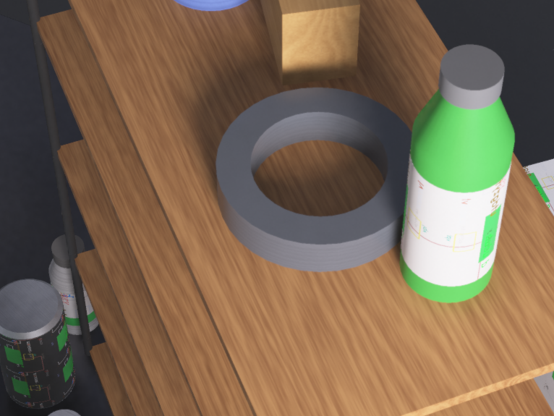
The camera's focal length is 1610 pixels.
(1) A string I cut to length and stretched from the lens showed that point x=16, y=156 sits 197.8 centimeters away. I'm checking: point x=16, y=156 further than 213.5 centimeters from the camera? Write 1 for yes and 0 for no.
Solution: 0
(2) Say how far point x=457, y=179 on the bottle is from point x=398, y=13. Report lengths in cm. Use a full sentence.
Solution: The vector from point x=457, y=179 on the bottle to point x=398, y=13 has a length of 28.3 centimeters.
